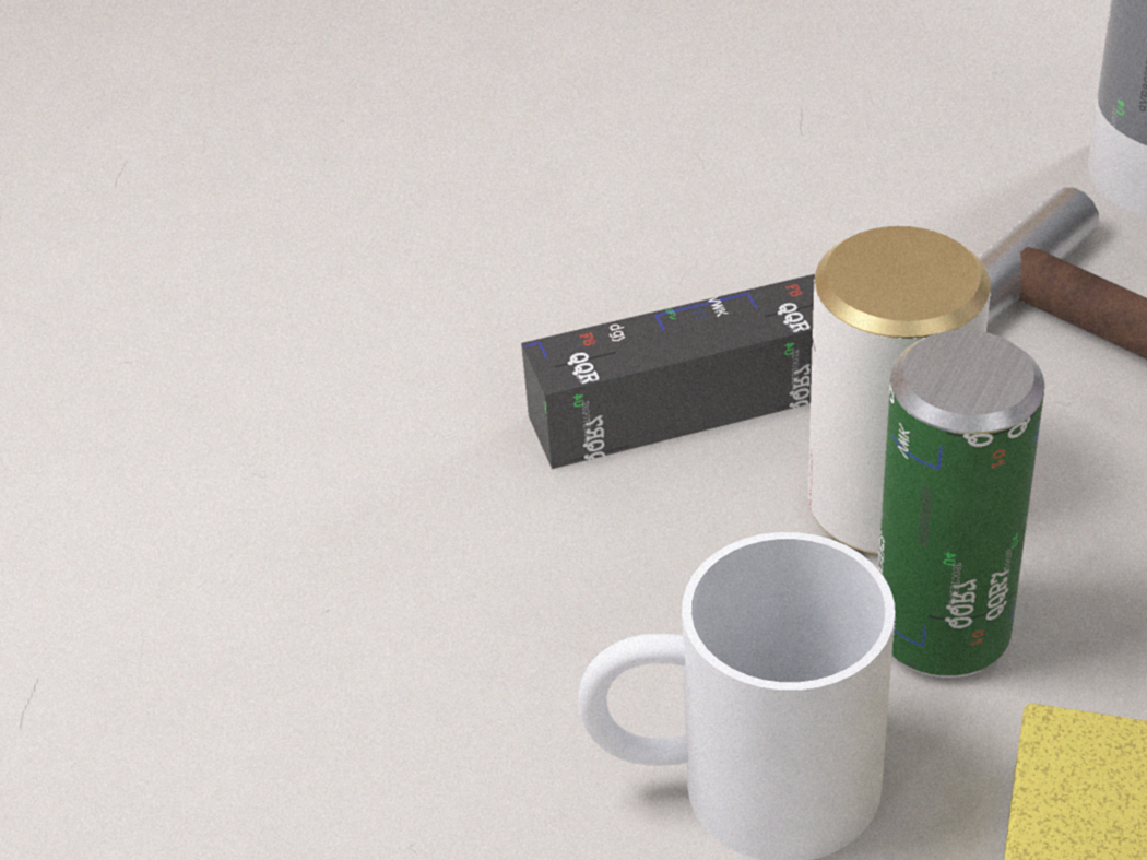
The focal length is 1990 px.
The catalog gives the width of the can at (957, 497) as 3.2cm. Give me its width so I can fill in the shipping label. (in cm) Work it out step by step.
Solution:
Real span: about 3.2 cm (given)
No estimate is needed, so the answer is 3.2 cm.
